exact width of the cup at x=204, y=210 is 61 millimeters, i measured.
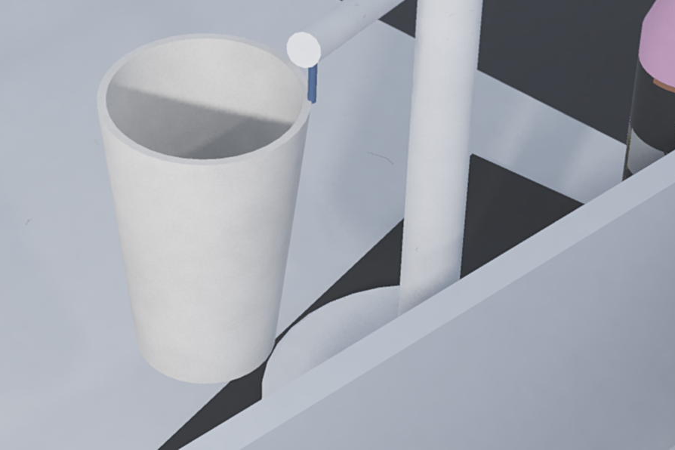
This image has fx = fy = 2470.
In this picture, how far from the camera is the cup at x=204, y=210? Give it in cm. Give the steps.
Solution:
Real size ≈ 6.1 cm (given)
Endpoints: (116, 222), (296, 192)
Apparent size = √((296 - 116)² + (222 - 192)²) = 182 px
Depth = focal length · real size / apparent size = 2470 · 6.1 / 182 = 82.8 cm
